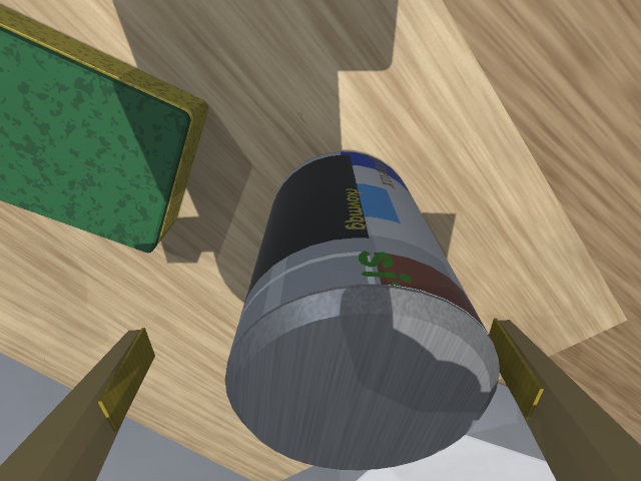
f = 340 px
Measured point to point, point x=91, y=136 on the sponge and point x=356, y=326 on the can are 12.6 centimeters apart.
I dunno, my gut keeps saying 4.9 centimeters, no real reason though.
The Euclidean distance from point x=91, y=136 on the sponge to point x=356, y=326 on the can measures 12.6 centimeters.
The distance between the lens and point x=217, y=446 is 30.2 centimeters.
